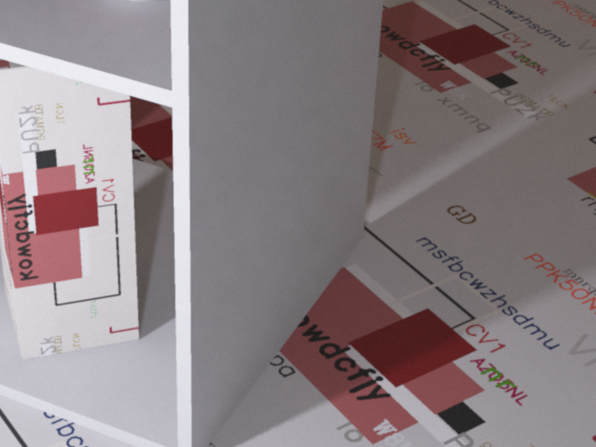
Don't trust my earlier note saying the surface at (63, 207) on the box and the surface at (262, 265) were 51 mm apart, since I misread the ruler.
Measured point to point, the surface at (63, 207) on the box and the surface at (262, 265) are 118 mm apart.
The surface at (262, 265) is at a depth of 776 mm.
